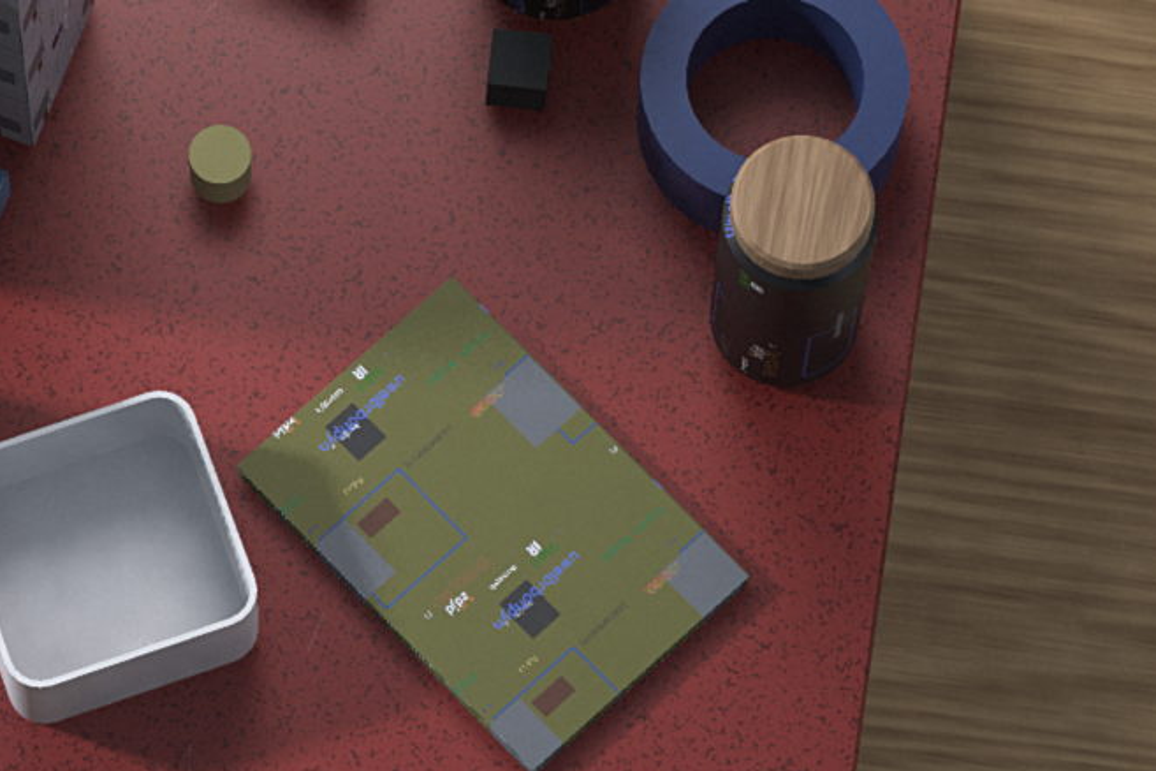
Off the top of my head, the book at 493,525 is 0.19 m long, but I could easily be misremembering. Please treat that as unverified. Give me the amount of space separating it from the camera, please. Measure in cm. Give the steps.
Physical span ≈ 18.4 cm
Opposite edges: (344, 372), (642, 677)
Span in pixels = √((642 - 344)² + (677 - 372)²) = 426 px
Focal length ≈ 7680 px
Depth = focal length × physical span / span in pixels = 7680 × 18.4 / 426 = 331.7 cm
